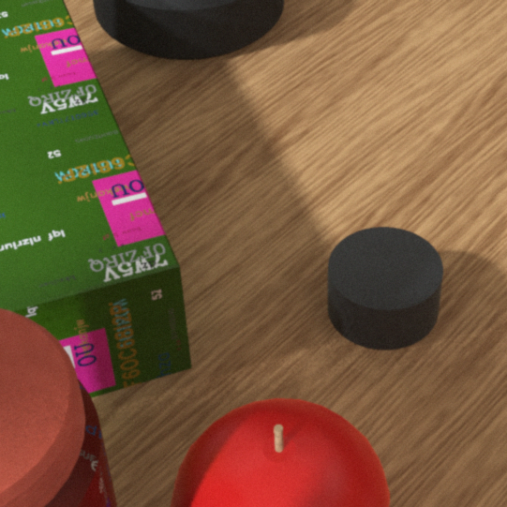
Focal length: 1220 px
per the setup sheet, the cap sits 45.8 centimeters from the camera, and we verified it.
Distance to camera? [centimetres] In camera coordinates, the cap has a depth of 45.8 centimeters.
